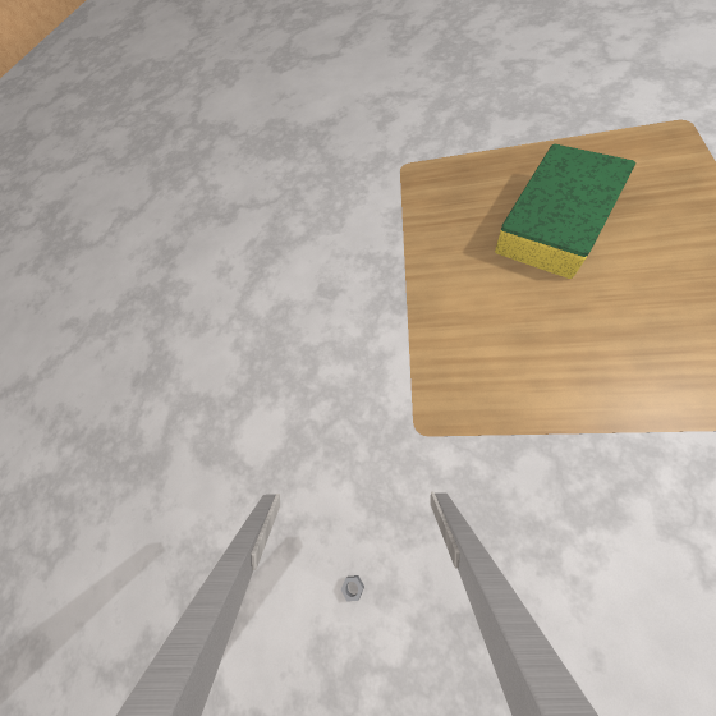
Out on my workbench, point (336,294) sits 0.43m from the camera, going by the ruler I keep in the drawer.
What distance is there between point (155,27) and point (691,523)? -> 1.401m
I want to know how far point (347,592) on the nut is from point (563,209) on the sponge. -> 0.441m
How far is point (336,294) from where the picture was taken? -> 0.43m
